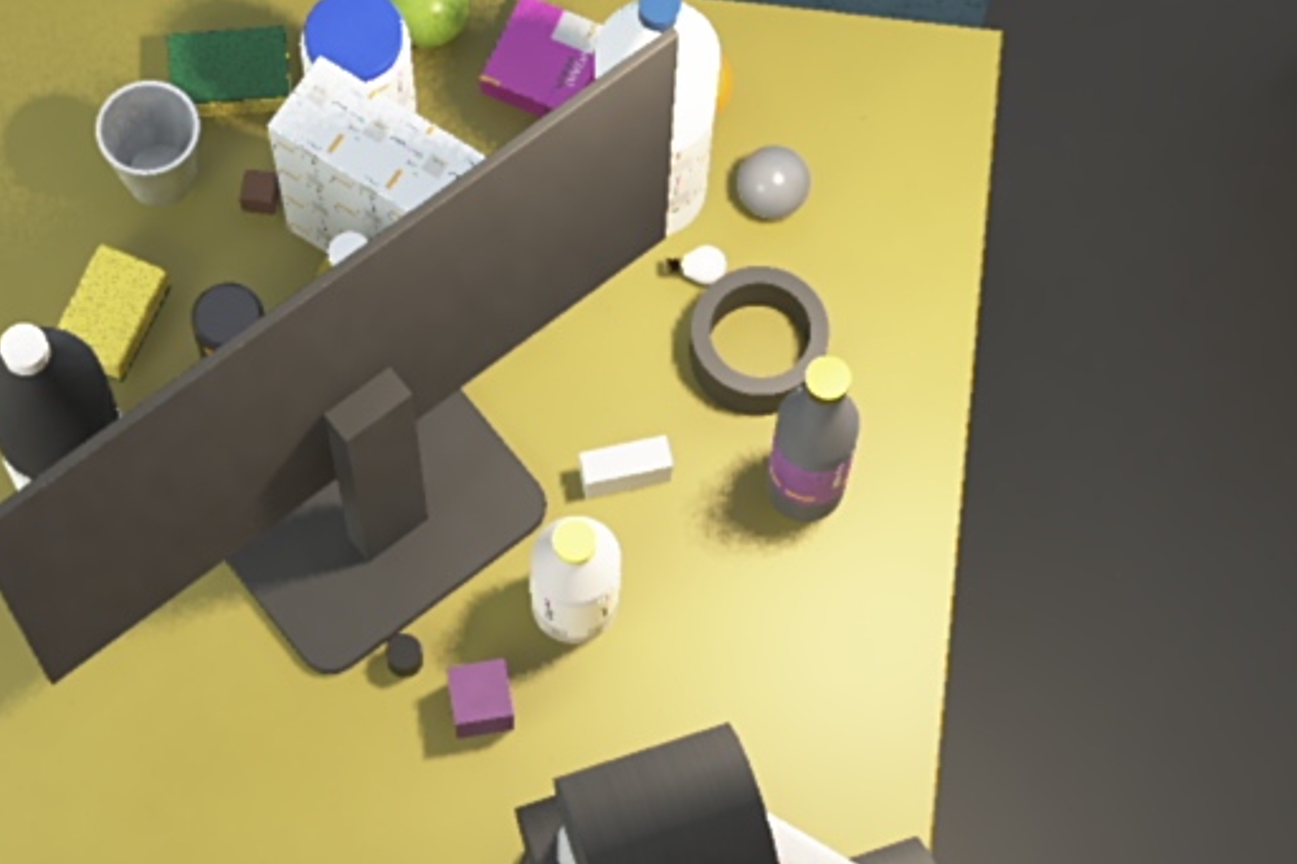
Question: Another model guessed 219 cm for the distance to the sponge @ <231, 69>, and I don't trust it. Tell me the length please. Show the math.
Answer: Depth ≈ 258.5 cm
Edge pixels: (168, 76), (286, 67)
Apparent span = sqrt((286 - 168)^2 + (76 - 67)^2) = 118 px
Focal length ≈ 3340 px
Physical span = depth * apparent span / focal length = 258.5 * 118 / 3340 = 9.1 cm
